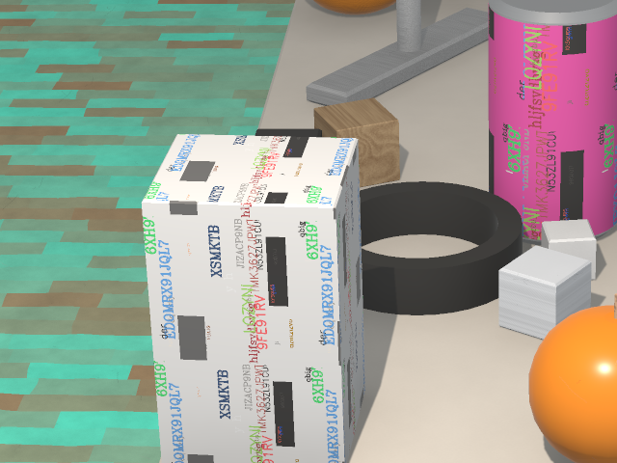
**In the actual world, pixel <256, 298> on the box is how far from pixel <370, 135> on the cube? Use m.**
0.29 metres

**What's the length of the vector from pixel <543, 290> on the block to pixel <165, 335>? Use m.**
0.192 metres

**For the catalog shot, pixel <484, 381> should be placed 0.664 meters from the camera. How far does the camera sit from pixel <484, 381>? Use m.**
0.935 metres

